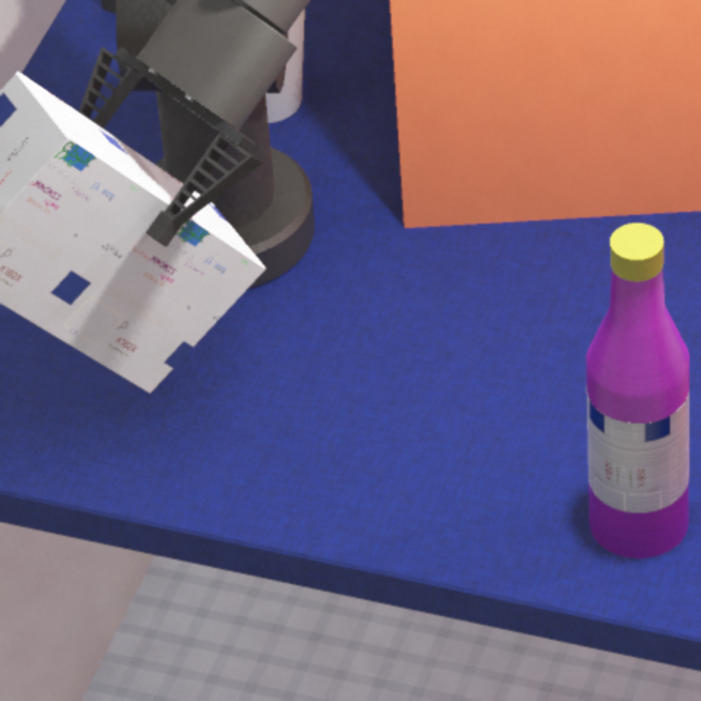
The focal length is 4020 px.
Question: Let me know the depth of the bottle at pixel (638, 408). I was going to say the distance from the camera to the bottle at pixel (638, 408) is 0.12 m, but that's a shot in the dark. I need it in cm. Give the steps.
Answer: Physical size ≈ 5.8 cm
Endpoints: (587, 390), (688, 390)
Size in the image = 688 − 587 = 101 px
Depth = focal length × physical size / size in the image = 4020 × 5.8 / 101 = 230.9 cm
